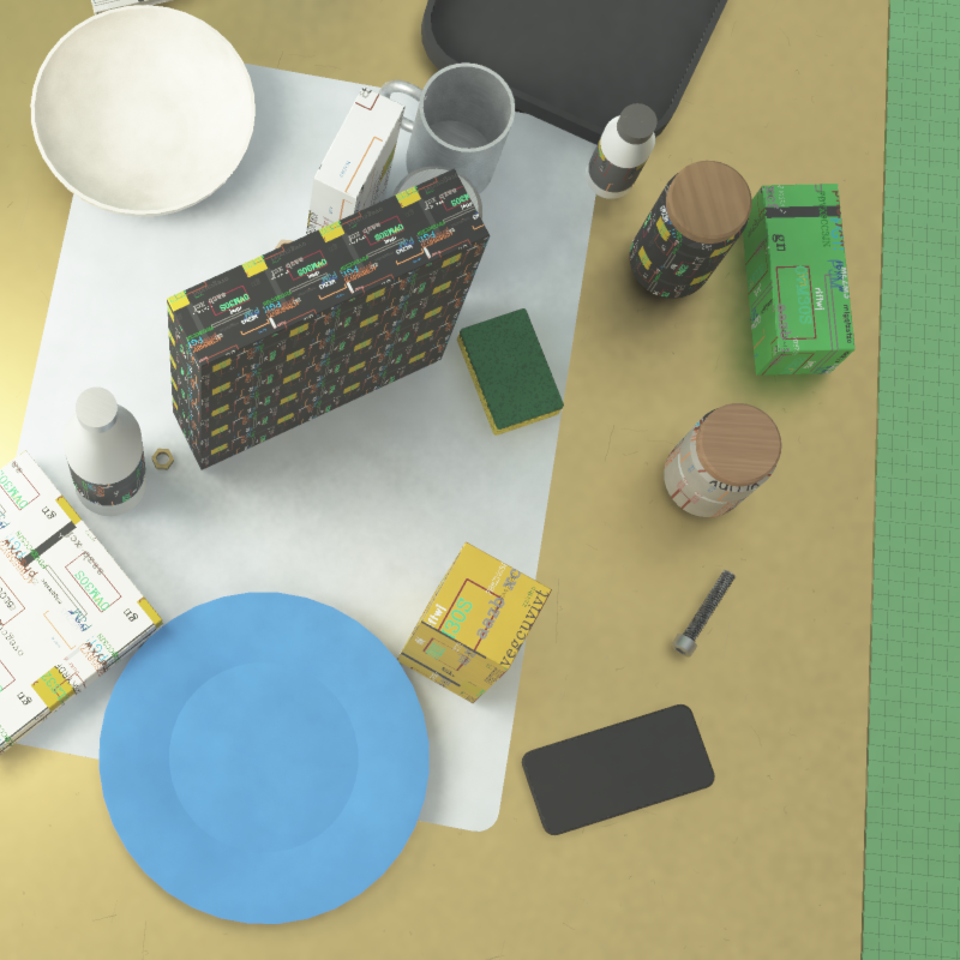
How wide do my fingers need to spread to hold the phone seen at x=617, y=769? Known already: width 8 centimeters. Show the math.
Physical size = 8.0 cm (given)
There's nothing to calculate: the width is 8.0 cm.
